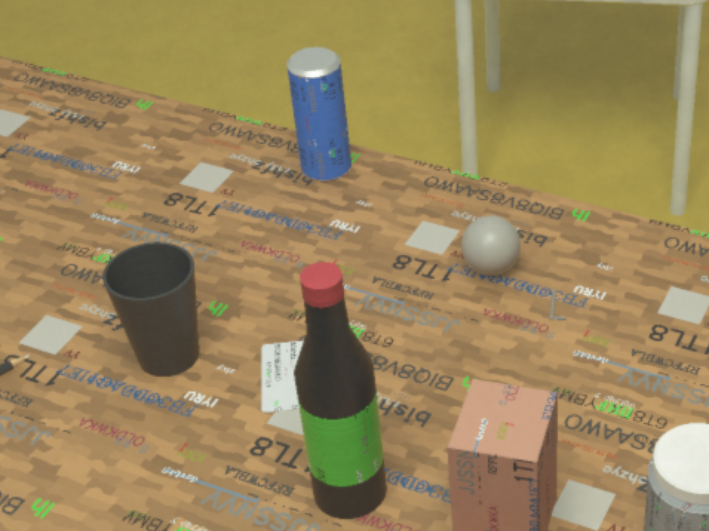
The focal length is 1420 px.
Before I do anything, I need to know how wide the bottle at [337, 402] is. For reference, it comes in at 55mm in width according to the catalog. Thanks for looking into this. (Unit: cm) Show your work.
True span ≈ 5.5 cm (as stated)
There's nothing to calculate: the width is 5.5 cm.
